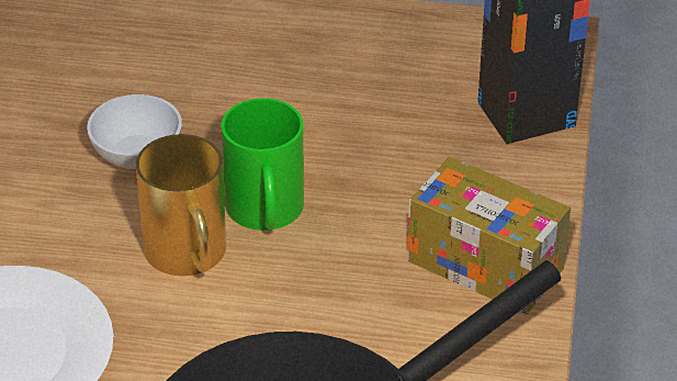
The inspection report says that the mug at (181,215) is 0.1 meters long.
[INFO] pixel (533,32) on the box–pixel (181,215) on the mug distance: 0.3 meters
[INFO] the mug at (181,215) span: 0.1 meters
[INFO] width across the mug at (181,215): 0.06 meters
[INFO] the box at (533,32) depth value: 1.4 meters
